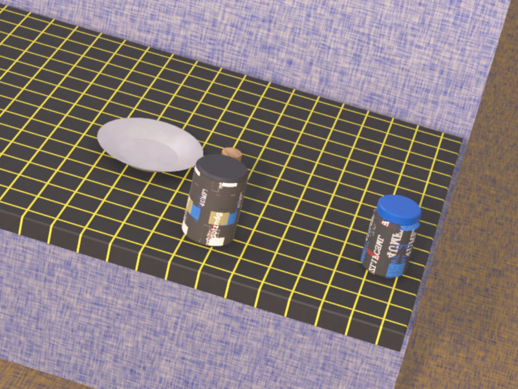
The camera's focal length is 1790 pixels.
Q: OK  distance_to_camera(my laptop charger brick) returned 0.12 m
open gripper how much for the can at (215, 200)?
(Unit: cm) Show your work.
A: Depth ≈ 244.8 cm
Edges: (189, 194), (240, 206)
Apparent size = sqrt((240 - 189)^2 + (206 - 194)^2) = 52 px
True size = depth * apparent size / focal length = 244.8 * 52 / 1790 = 7.1 cm
